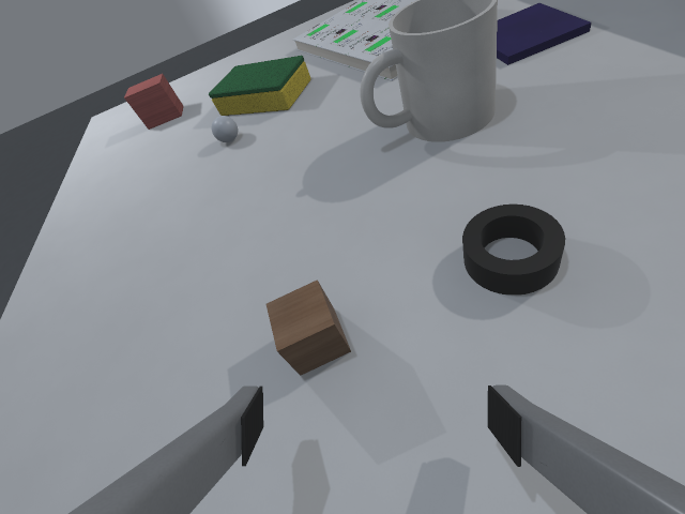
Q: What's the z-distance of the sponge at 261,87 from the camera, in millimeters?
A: Approximately 406 mm.
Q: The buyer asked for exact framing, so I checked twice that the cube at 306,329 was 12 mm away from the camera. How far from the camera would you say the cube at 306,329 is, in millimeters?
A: About 187 mm, going by the photo. Is 12 mm a typo?
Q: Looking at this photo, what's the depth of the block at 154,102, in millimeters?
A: Maybe 481 mm.
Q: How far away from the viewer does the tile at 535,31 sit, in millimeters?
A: Around 355 mm.
